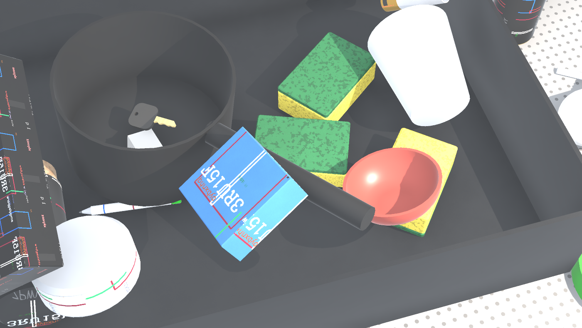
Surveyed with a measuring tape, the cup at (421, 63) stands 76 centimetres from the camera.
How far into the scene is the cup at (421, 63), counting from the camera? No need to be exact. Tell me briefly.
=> Depth: 76 centimetres.
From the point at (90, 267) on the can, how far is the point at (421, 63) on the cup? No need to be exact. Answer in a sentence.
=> It comes to 36 centimetres.
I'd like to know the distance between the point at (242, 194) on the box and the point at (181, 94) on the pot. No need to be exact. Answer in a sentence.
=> It comes to 24 centimetres.
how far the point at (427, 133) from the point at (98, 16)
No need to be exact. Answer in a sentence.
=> It comes to 37 centimetres.
